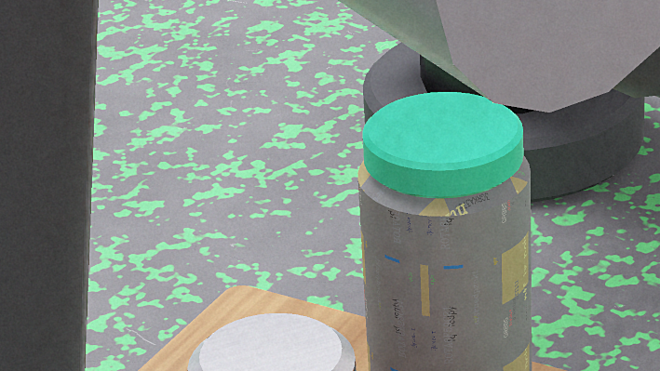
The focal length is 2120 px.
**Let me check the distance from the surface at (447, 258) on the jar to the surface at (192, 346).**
0.166 m

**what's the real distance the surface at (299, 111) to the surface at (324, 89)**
0.026 m

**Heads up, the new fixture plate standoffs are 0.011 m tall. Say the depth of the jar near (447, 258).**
0.794 m

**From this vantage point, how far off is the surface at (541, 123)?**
1.006 m

